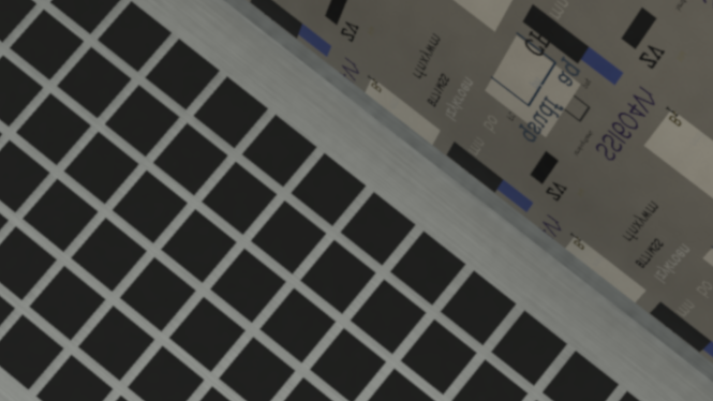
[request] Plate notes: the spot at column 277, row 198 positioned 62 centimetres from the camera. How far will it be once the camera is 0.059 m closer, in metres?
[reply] 0.561 m
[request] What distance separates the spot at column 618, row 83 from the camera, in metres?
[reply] 0.538 m
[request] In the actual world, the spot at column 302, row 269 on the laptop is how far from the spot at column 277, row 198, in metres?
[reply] 0.025 m
